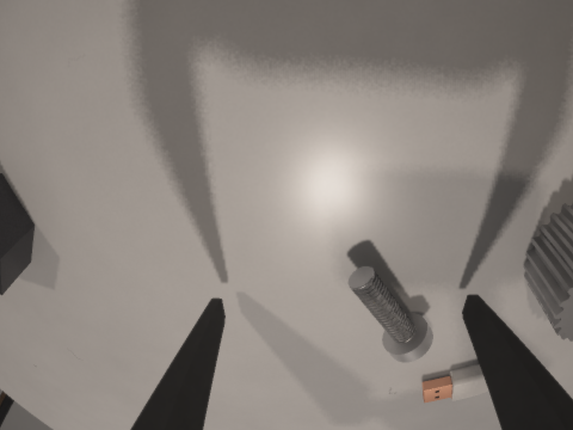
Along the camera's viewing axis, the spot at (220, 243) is 9.4 centimeters out.
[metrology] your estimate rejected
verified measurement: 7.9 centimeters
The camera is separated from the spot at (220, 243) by 7.9 centimeters.
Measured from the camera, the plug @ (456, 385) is 9.3 centimeters away.
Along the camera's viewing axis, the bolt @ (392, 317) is 7.4 centimeters out.
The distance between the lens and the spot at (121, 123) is 6.6 centimeters.
